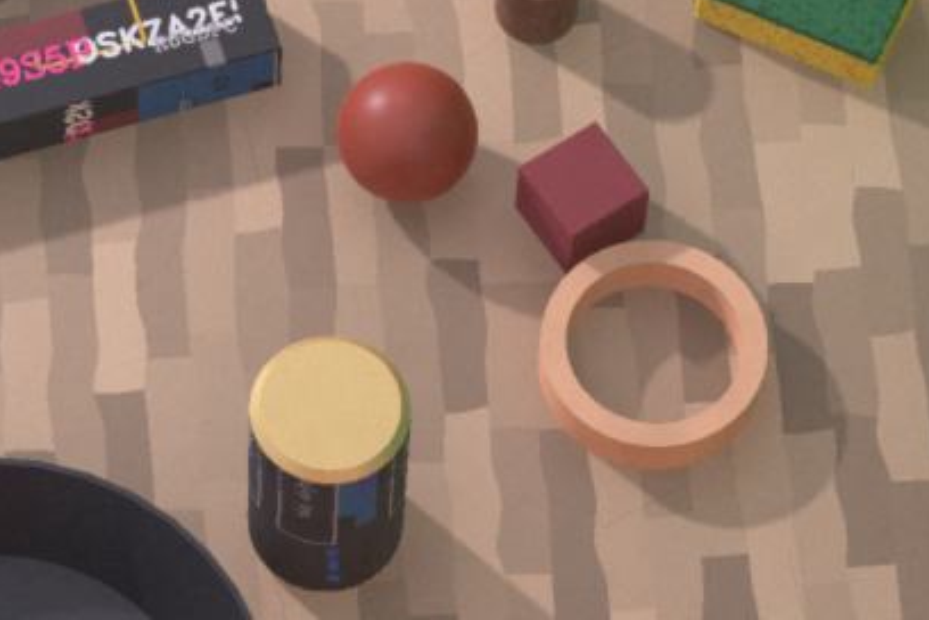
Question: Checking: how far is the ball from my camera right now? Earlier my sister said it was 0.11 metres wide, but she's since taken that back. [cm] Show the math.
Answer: True size ≈ 6.0 cm
Edge pixels: (338, 132), (477, 132)
Size in pixels = 477 - 338 = 139 px
Focal length ≈ 6590 px
Distance from the camera = focal length · true size / size in pixels = 6590 · 6.0 / 139 = 284.5 cm
